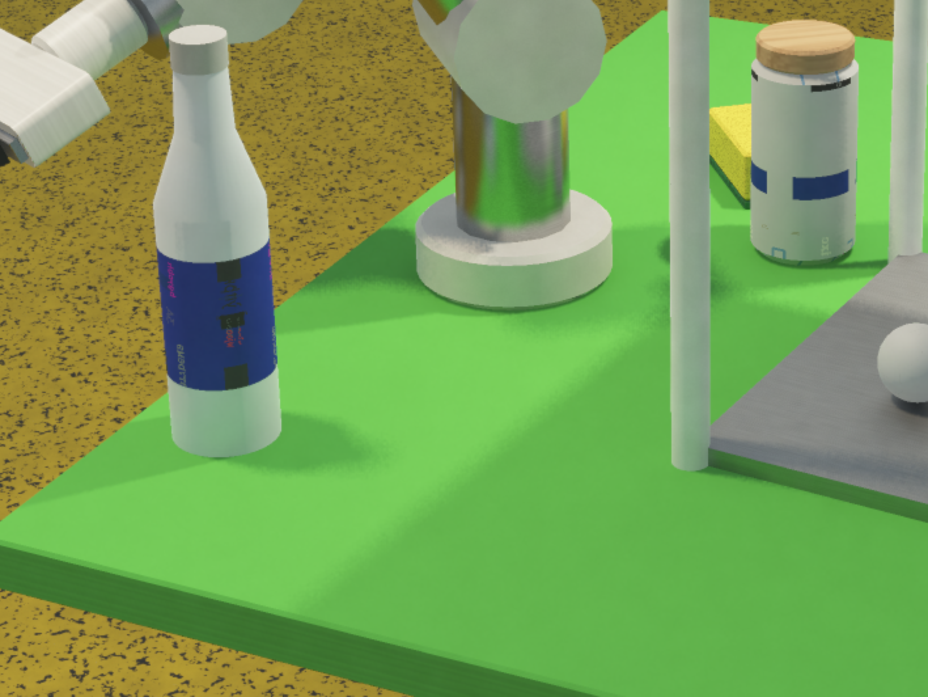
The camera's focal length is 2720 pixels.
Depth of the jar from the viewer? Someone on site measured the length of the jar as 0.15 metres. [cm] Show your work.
Physical span ≈ 15.0 cm, as given
Edges: (803, 265), (805, 20)
Span in pixels = √((805 − 803)² + (265 − 20)²) = 245 px
Distance = focal length × physical span / span in pixels = 2720 × 15.0 / 245 = 166.5 cm
